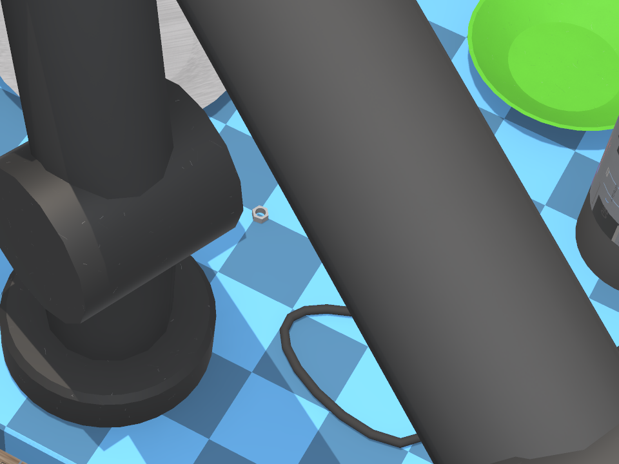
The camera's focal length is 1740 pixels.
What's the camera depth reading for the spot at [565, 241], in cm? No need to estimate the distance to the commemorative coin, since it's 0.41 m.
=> The camera is 112.6 cm from the spot at [565, 241].
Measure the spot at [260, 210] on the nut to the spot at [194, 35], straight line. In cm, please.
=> Just about 15.1 cm.
